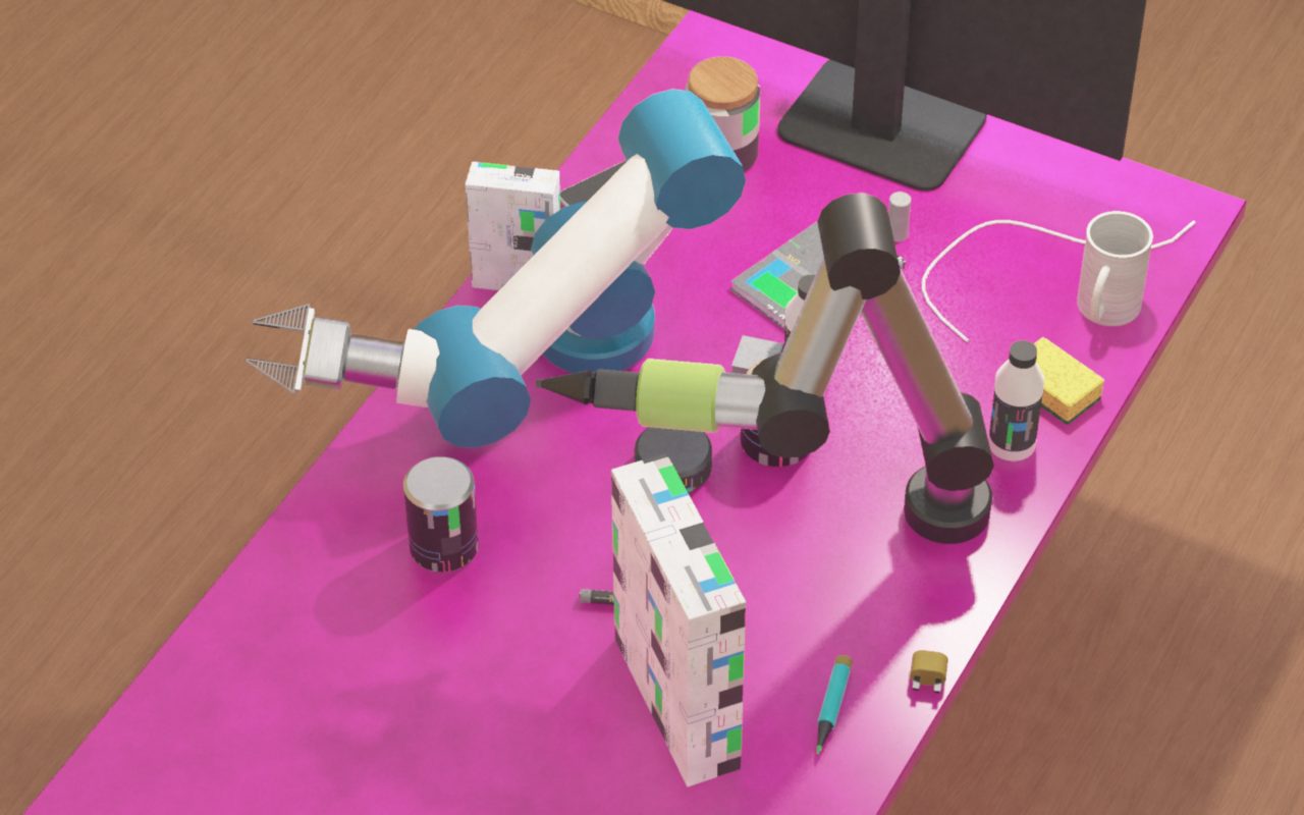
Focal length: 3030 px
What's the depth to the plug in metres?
roughly 3.1 meters

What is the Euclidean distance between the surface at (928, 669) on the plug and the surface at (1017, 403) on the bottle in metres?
roughly 0.33 meters

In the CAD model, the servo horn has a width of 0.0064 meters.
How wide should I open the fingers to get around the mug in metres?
roughly 0.07 meters

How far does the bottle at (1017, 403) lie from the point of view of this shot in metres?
roughly 3.26 meters

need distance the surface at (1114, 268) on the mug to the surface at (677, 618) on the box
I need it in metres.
roughly 0.8 meters

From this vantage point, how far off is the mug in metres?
roughly 3.39 meters

